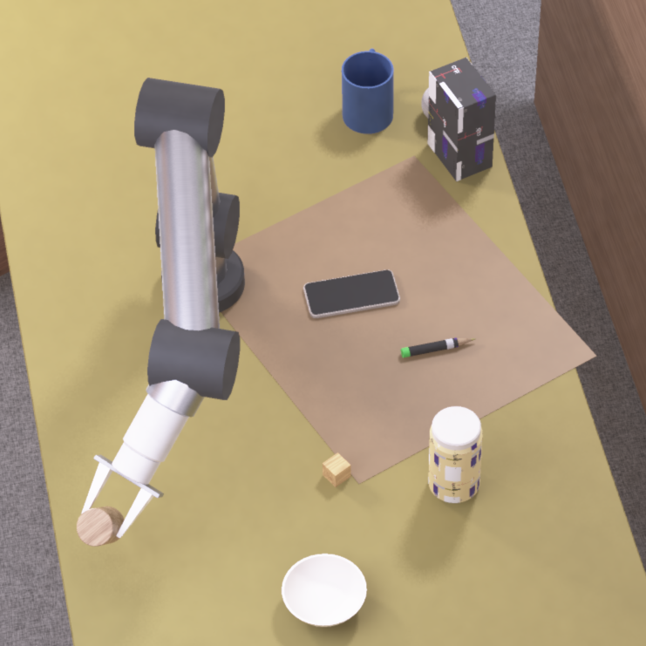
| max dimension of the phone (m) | 0.14 |
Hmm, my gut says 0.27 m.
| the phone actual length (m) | 0.14 |
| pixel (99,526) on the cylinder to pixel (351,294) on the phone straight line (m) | 0.64 |
